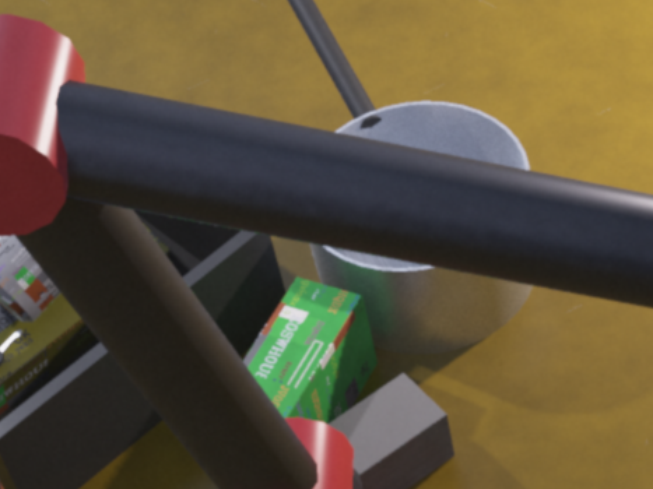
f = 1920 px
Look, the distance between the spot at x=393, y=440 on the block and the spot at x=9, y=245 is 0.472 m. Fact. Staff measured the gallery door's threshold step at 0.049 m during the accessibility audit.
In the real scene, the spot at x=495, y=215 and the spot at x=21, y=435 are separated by 0.747 m, point to point.
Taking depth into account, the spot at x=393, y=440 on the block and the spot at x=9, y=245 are 0.472 m apart.
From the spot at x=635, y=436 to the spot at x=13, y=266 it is 0.697 m.
